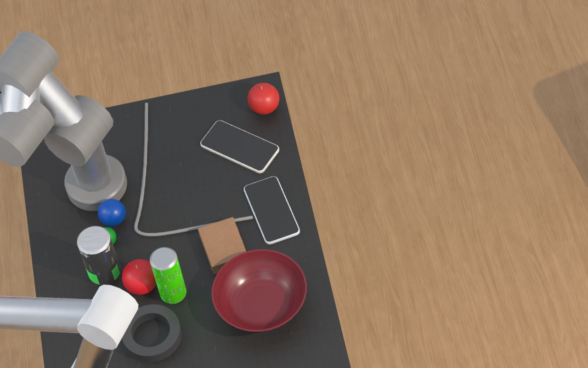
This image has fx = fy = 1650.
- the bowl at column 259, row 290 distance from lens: 3.25 m.
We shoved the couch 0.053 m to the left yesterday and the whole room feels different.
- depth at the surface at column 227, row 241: 3.3 m.
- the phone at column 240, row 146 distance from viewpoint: 3.46 m.
